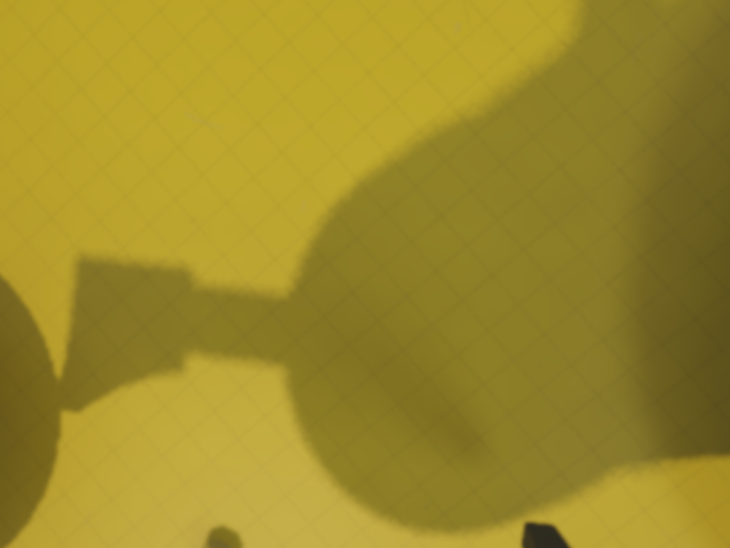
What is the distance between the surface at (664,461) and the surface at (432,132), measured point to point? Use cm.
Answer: 8.9 cm
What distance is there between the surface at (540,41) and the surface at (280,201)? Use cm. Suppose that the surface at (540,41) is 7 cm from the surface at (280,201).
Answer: 7 cm
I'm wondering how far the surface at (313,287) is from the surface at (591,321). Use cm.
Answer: 6.5 cm
